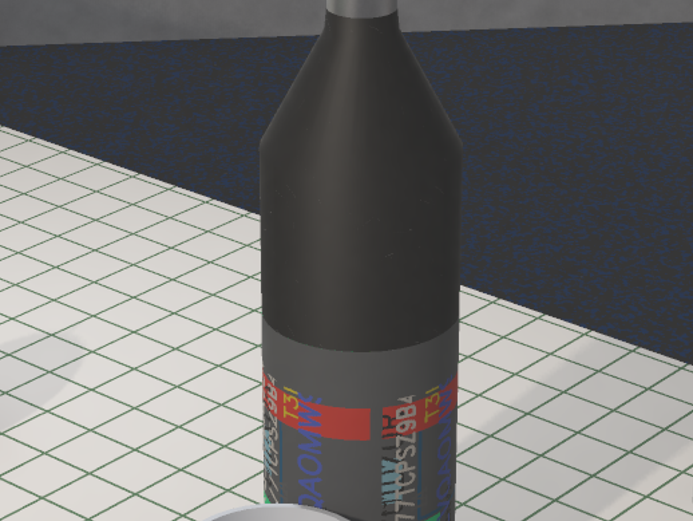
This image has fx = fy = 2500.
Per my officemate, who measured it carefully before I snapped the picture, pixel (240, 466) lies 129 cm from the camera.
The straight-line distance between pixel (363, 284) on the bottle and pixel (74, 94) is 341 cm.
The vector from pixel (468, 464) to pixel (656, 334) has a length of 228 cm.
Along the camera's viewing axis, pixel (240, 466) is 129 cm out.
